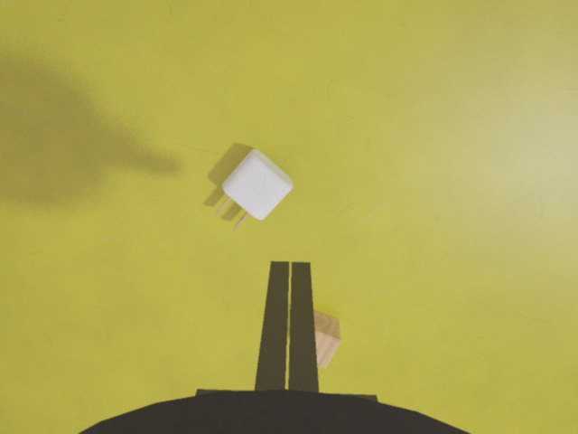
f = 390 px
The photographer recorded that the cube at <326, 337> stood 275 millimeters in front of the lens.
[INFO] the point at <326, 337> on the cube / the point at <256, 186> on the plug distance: 117 millimeters.
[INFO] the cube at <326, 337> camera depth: 275 millimeters.
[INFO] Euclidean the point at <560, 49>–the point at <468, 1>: 63 millimeters.
